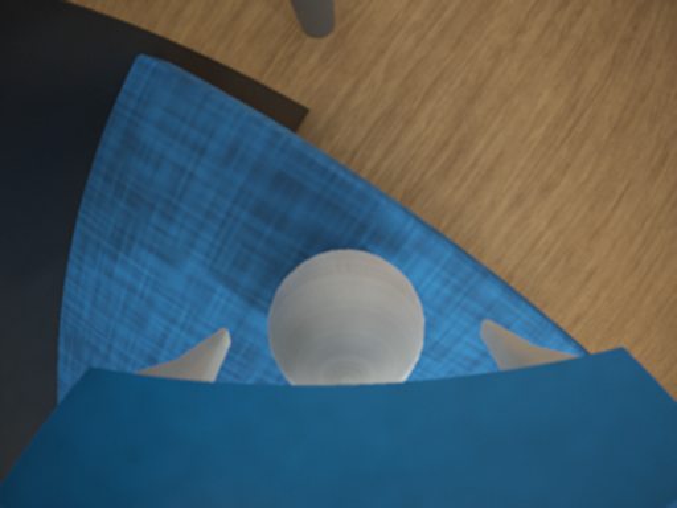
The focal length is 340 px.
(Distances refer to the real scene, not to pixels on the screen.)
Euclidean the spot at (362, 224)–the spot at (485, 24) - 93.8 cm.
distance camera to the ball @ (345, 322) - 9.4 cm.
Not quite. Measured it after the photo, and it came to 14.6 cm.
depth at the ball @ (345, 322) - 14.6 cm.
